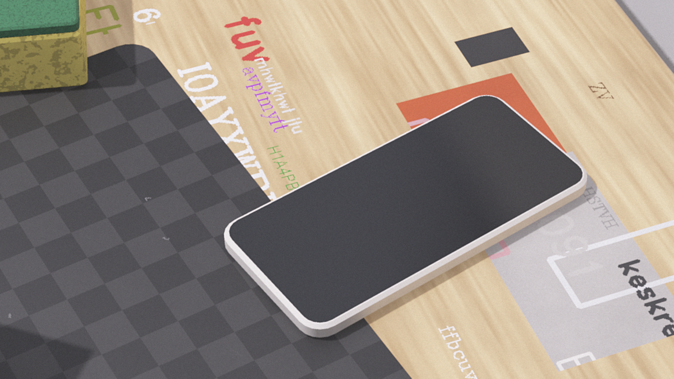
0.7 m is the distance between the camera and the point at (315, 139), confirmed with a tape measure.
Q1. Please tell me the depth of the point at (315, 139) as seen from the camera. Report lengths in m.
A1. 0.7 m.

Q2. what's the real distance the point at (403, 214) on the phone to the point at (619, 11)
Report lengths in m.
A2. 0.17 m.

